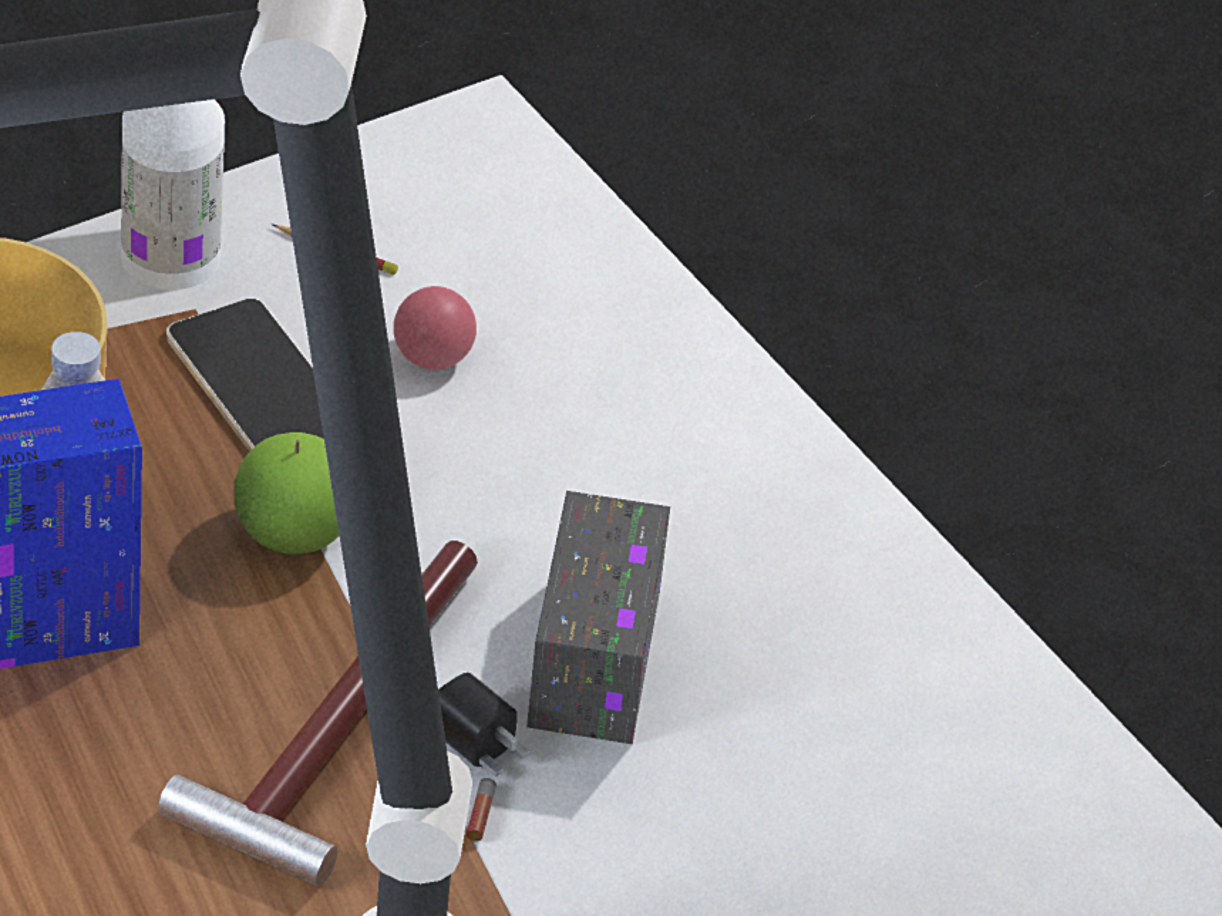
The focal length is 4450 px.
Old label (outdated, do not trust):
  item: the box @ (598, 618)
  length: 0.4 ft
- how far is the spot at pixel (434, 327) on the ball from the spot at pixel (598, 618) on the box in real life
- 1 ft
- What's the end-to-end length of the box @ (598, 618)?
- 0.5 ft
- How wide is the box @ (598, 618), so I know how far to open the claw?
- 0.2 ft
